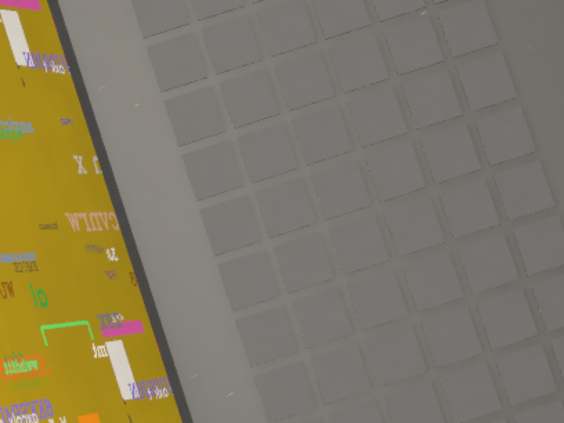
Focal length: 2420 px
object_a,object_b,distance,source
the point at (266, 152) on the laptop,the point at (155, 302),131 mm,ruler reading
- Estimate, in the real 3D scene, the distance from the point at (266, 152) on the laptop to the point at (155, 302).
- 131 mm
